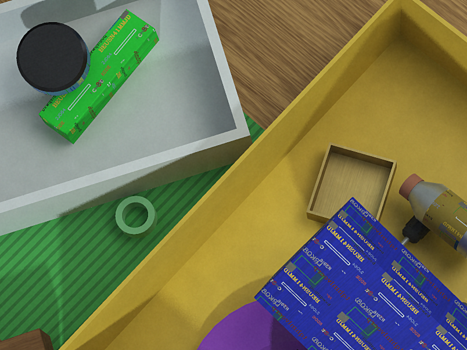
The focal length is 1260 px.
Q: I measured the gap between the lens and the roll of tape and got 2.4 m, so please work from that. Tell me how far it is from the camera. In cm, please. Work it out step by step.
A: Distance = 240.0 cm, as given
No estimate is needed, so the answer is 240.0 cm.
